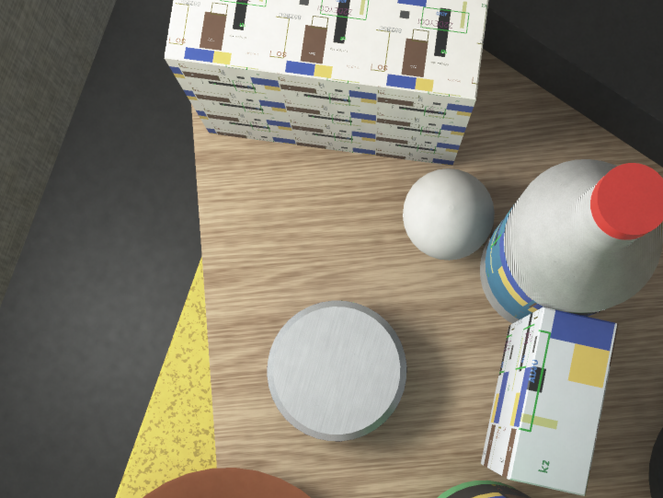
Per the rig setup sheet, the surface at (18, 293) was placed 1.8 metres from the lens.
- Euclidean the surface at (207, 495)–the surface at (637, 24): 0.44 metres.
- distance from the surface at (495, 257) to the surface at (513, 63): 0.19 metres.
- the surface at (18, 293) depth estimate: 1.8 metres.
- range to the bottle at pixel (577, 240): 0.69 metres.
